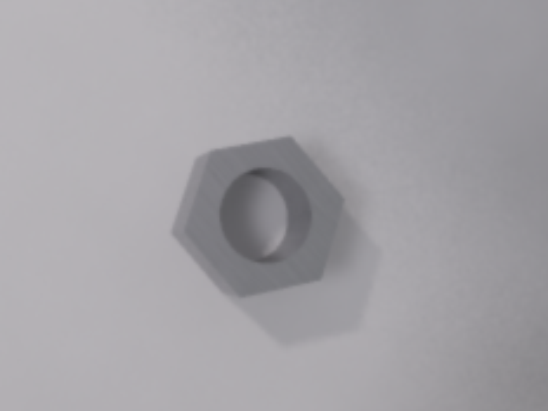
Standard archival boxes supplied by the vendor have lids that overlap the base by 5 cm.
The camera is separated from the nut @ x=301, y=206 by 21.8 cm.
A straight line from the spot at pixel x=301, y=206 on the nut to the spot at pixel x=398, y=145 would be 4.2 cm long.
